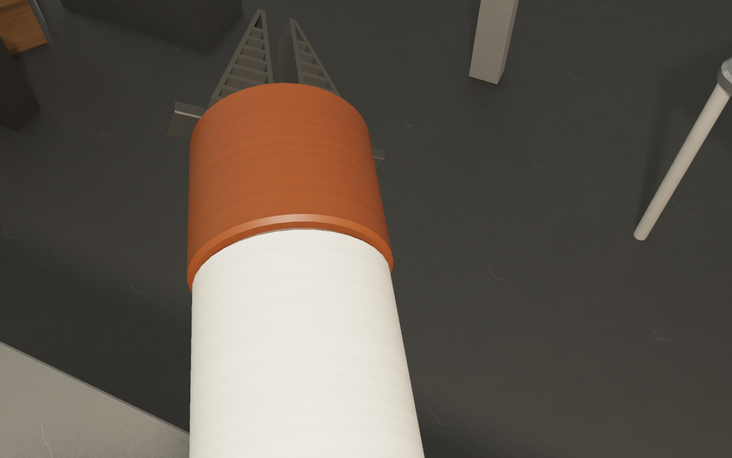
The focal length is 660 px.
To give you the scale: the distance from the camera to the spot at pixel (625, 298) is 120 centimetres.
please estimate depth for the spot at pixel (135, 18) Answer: 161.2 centimetres
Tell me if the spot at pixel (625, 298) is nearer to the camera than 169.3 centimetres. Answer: Yes
